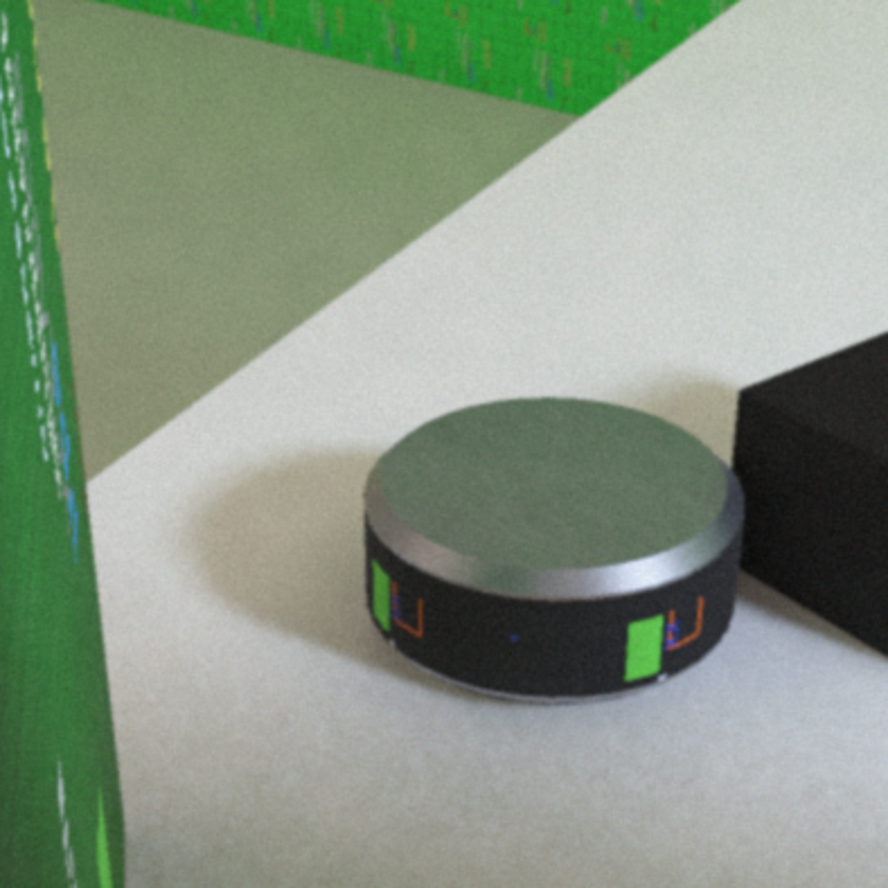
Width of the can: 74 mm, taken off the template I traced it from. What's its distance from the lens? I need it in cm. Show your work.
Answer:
Physical size ≈ 7.4 cm (given)
Endpoints: (366, 551), (740, 551)
Size in pixels = 740 − 366 = 374 px
Focal length ≈ 1940 px
Depth = focal length × physical size / size in pixels = 1940 × 7.4 / 374 = 38.4 cm
